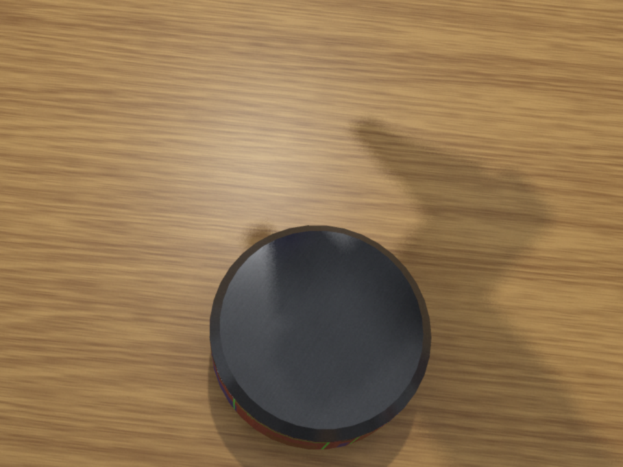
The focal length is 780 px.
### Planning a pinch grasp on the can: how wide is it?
My estimate is 8.4 cm.

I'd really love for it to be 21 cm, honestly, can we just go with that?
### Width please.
It's about 8.4 cm across.

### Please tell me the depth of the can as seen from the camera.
Approximately 29.3 cm.

